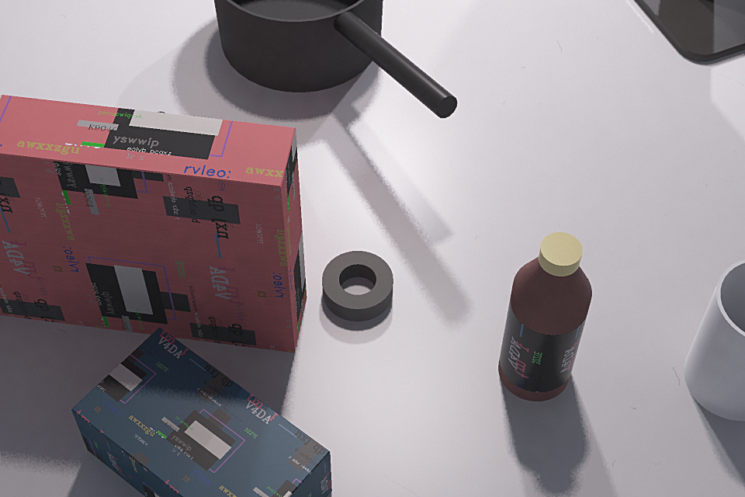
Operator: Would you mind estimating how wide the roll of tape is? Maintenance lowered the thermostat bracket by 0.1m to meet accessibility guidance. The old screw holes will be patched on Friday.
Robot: 0.06m
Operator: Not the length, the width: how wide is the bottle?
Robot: 0.057m
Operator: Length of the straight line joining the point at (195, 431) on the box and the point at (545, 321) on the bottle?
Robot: 0.269m
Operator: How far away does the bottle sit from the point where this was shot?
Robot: 0.87m
